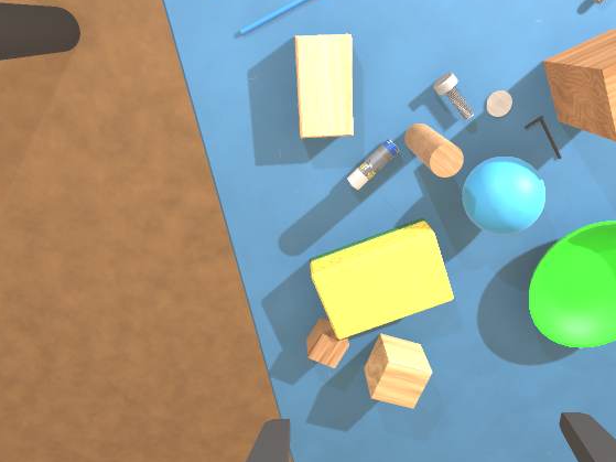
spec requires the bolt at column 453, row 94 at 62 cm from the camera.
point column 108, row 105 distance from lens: 114 cm
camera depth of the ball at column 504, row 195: 39 cm
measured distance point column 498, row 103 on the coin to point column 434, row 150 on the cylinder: 11.1 cm
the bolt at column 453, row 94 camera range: 40.6 cm
